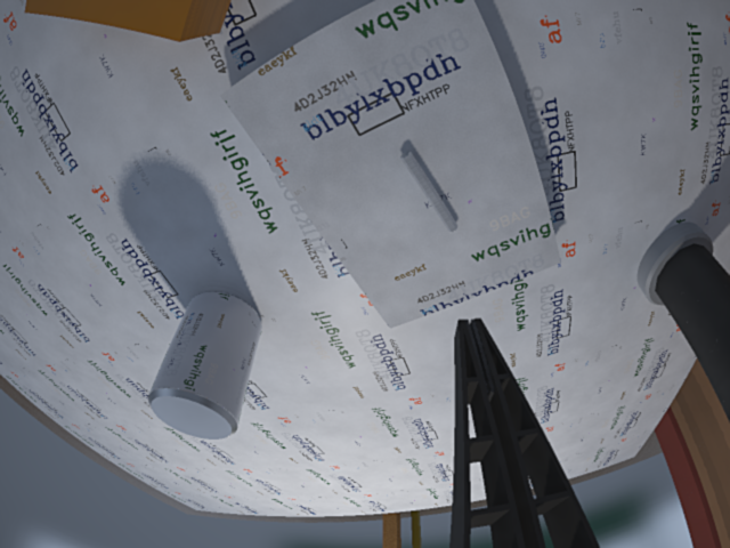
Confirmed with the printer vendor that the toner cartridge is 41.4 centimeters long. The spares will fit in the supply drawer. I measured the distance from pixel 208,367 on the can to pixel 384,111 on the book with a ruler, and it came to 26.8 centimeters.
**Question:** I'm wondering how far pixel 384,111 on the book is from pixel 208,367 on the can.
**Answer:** 26.8 centimeters.

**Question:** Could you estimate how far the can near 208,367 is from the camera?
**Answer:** 32 centimeters.

